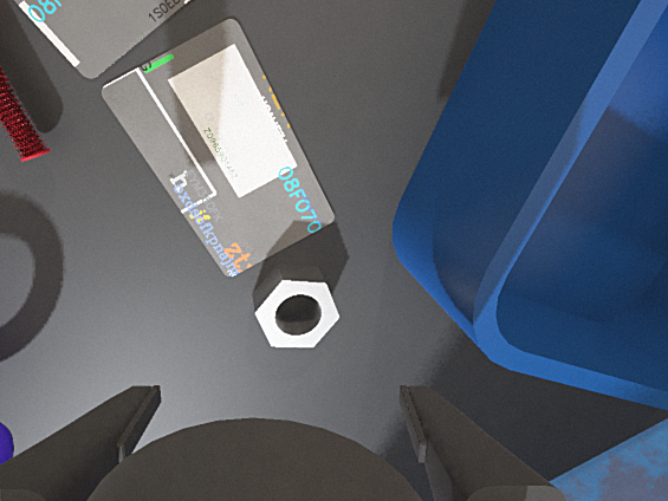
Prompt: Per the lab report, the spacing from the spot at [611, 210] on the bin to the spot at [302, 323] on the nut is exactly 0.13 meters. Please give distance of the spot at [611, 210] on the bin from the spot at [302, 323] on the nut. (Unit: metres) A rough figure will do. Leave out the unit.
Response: 0.13

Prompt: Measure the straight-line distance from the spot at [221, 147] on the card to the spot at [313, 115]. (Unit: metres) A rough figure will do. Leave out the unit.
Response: 0.03

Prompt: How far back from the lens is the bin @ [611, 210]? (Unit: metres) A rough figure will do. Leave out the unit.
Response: 0.18

